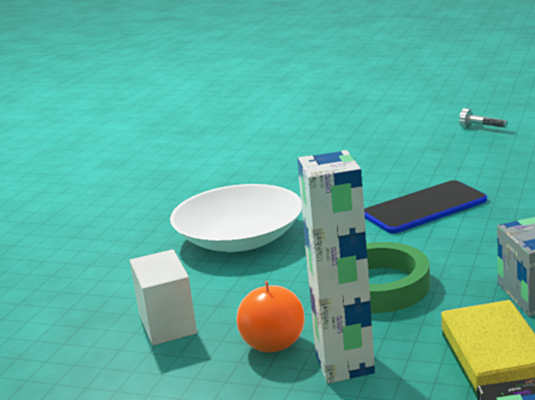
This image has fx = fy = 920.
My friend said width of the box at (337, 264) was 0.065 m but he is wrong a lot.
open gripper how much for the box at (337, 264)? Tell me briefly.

It's about 0.049 m across.

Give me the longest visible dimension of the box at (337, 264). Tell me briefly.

I'd put the box at (337, 264) at 0.195 m.

